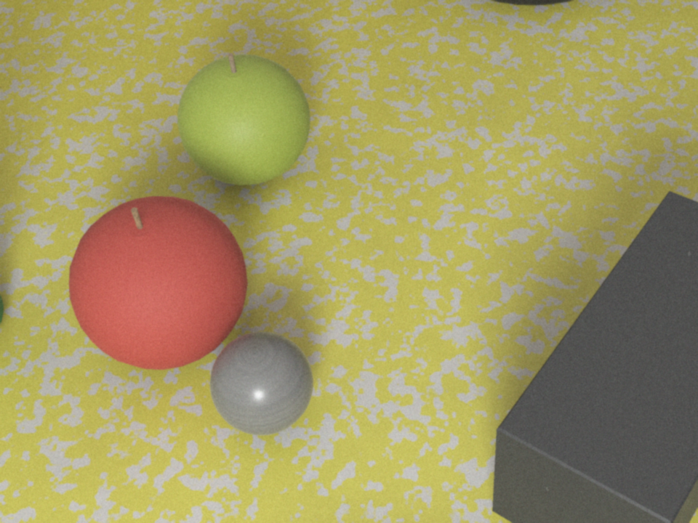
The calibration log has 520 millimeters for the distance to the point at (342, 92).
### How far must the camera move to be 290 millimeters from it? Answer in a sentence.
That comes to 230 millimeters.

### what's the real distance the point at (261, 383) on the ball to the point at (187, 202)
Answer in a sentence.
Going straight from the point at (261, 383) on the ball to the point at (187, 202) covers 82 millimeters.

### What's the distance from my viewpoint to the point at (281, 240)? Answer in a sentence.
The distance from the camera to the point at (281, 240) is 454 millimeters.

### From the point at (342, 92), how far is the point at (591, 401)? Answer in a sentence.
A straight line from the point at (342, 92) to the point at (591, 401) would be 254 millimeters long.

